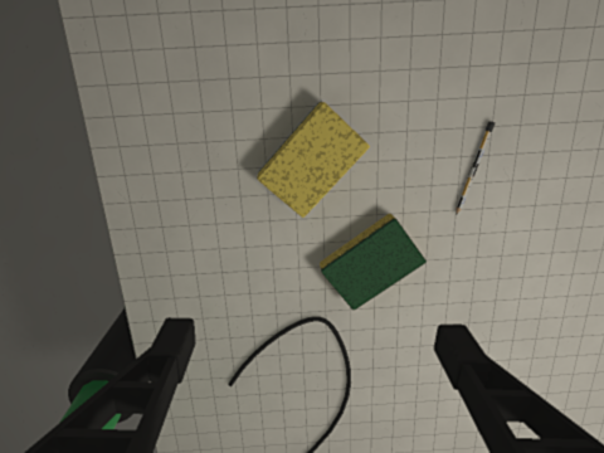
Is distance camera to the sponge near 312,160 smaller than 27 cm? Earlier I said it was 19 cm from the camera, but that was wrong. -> no
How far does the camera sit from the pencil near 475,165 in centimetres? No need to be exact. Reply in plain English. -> 43 cm.
